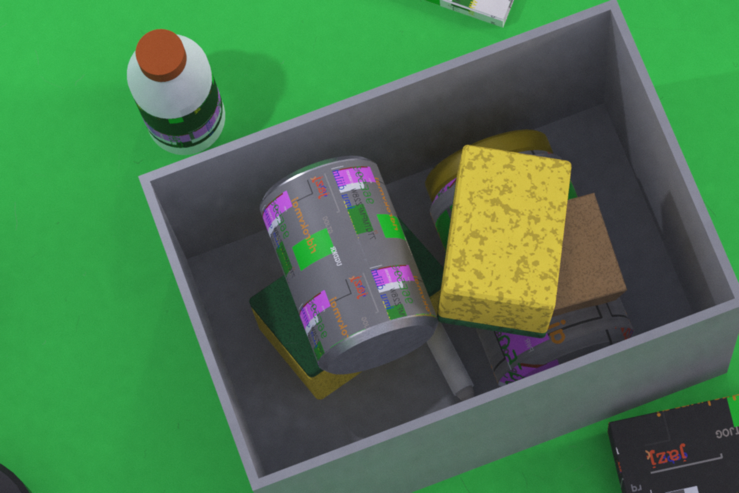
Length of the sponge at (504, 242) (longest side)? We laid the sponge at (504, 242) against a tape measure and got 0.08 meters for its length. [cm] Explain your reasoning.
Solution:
True span = 8.0 cm, as given
Answer: 8.0 cm
